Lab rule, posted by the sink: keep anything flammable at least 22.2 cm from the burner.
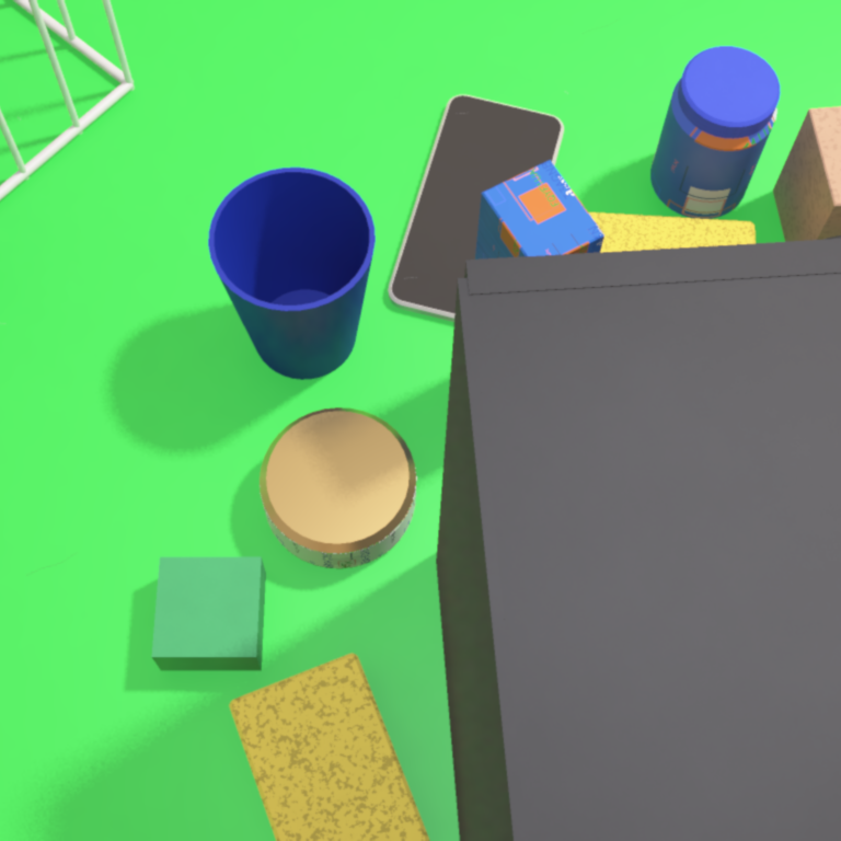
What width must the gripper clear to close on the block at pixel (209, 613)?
5.6 cm
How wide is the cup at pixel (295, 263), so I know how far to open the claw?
8.3 cm
